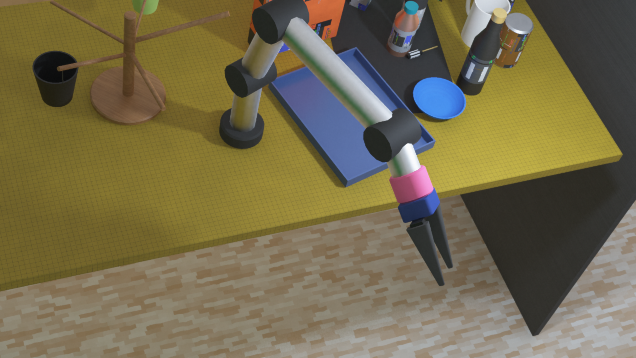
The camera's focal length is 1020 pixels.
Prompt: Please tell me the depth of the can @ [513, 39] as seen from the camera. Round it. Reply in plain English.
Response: 2.3 m, roughly.

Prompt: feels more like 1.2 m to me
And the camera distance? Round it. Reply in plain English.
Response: Roughly 2.3 m.

